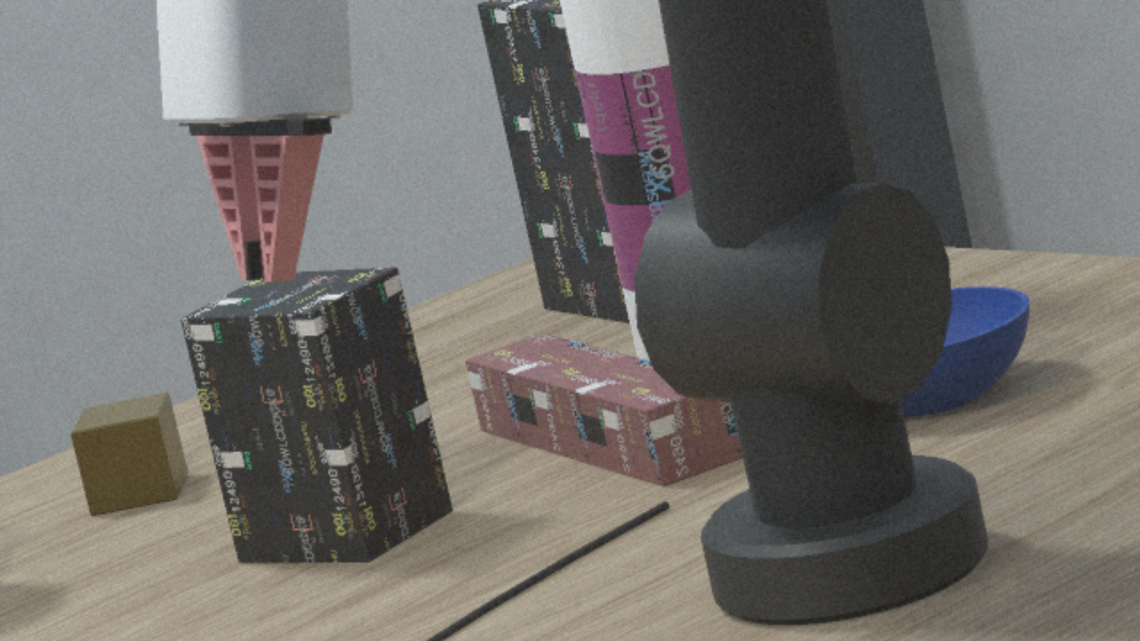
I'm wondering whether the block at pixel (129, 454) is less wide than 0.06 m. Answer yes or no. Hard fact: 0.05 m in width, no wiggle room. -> Yes.
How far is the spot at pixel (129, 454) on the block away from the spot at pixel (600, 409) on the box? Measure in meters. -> Approximately 0.25 m.
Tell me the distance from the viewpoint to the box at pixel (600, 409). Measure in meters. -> Approximately 2.14 m.
